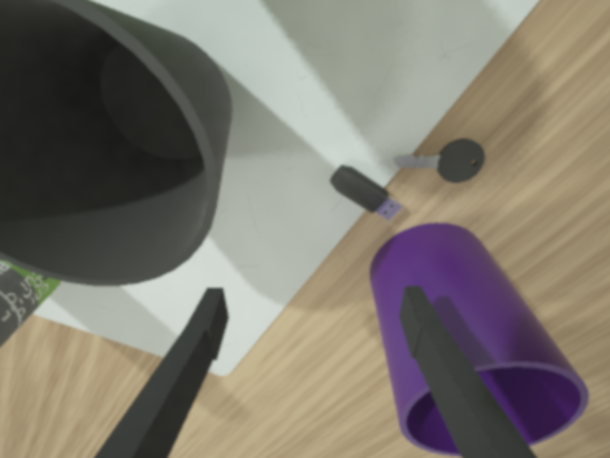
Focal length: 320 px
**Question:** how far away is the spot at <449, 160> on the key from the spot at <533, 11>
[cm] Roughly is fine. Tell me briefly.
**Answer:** roughly 7 cm

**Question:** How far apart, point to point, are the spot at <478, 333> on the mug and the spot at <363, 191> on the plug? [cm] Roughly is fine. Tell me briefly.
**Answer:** That's roughly 8 cm.

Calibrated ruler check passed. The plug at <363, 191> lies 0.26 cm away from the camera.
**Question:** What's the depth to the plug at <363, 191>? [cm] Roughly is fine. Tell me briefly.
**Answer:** That 0.26 cm doesn't fit this picture. I'd estimate 17 cm.

